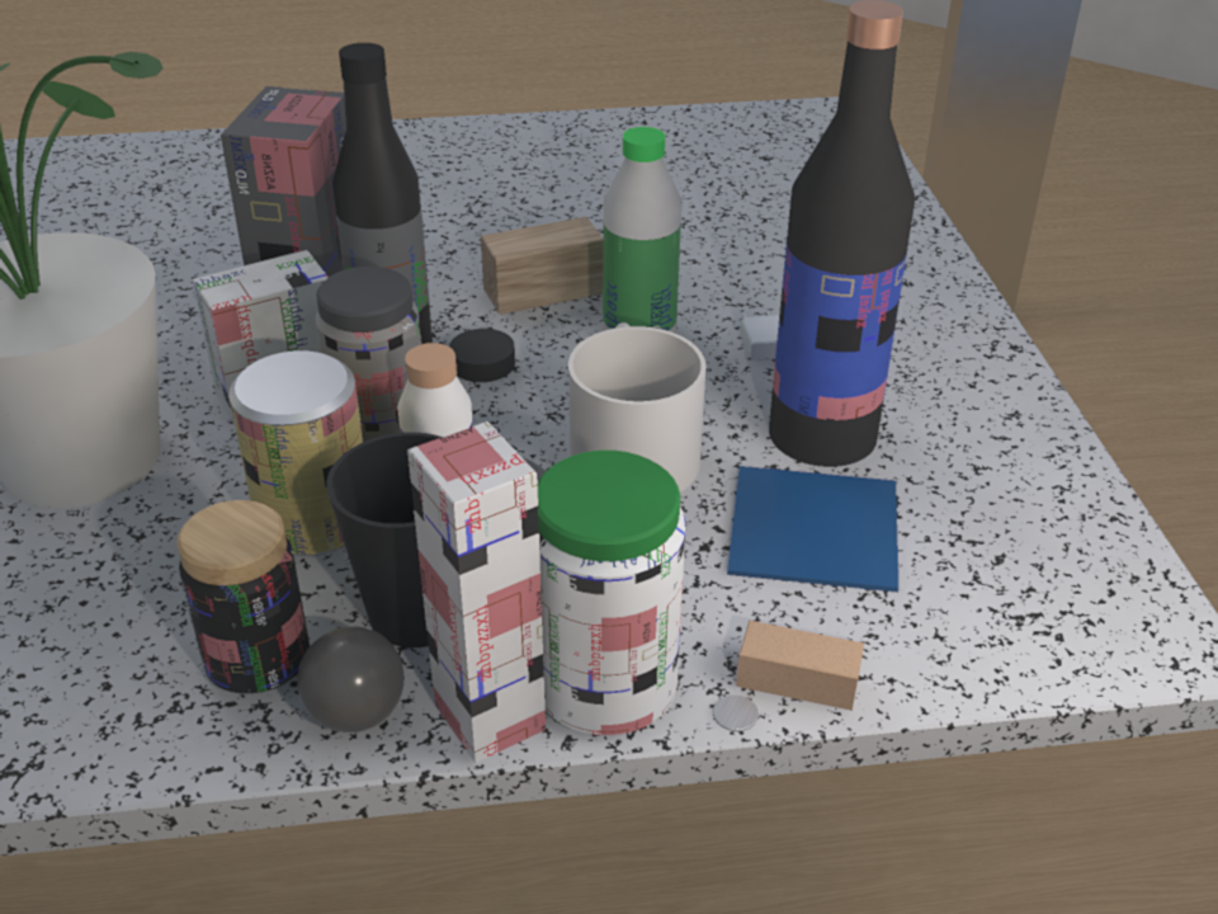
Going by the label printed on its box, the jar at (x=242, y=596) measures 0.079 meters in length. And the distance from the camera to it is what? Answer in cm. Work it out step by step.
Physical size = 7.9 cm (from the question)
Endpoints: (221, 502), (268, 689)
Size in the image = √((268 − 221)² + (689 − 502)²) = 193 px
Focal length ≈ 1380 px
Depth = focal length × physical size / size in the image = 1380 × 7.9 / 193 = 56.5 cm
